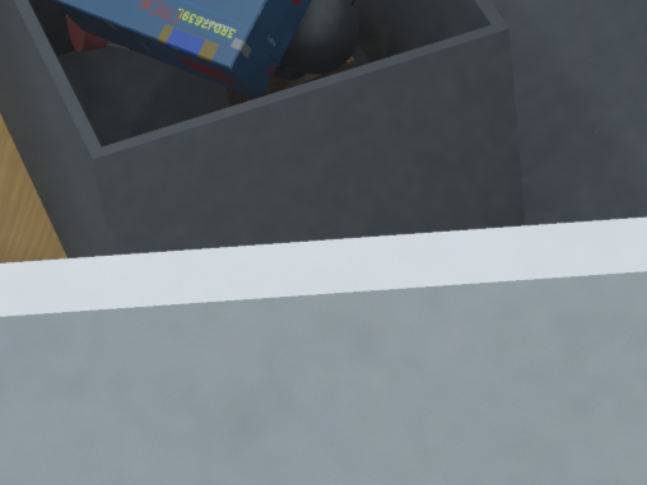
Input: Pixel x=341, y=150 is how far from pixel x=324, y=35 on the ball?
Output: 3.6 in
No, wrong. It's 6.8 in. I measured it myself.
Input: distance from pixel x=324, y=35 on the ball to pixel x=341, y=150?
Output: 6.8 in
